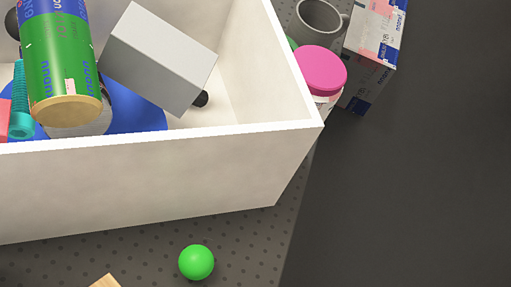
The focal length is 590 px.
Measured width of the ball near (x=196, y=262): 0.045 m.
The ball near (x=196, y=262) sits 0.75 m from the camera.
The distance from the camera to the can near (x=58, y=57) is 0.631 m.
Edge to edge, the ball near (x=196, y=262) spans 0.045 m.
